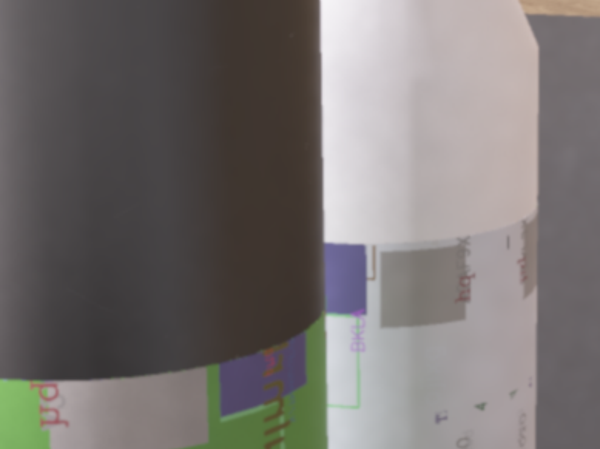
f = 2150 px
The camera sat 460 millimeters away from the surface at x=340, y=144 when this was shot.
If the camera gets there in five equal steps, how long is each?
That comes to 92 millimeters.

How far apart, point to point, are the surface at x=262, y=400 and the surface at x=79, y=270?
It comes to 43 millimeters.

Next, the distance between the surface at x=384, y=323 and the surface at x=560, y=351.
It comes to 412 millimeters.

